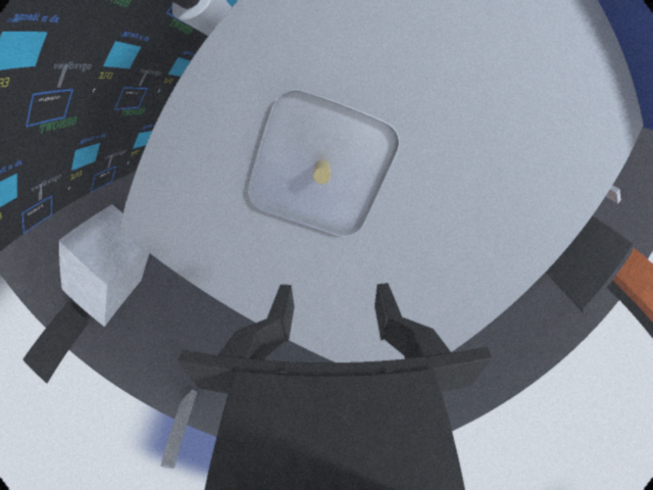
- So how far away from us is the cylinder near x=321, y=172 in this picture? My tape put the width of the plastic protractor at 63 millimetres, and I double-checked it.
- About 376 millimetres.
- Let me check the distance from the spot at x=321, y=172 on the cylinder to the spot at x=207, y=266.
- About 369 millimetres.
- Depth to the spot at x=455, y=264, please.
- About 557 millimetres.
